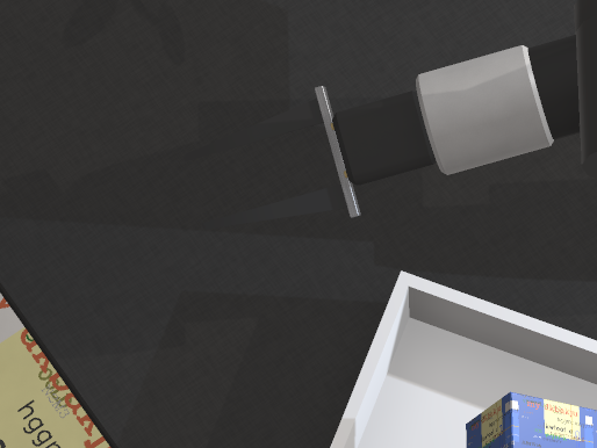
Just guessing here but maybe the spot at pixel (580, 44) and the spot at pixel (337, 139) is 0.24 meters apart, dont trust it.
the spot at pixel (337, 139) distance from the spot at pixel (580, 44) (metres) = 0.21
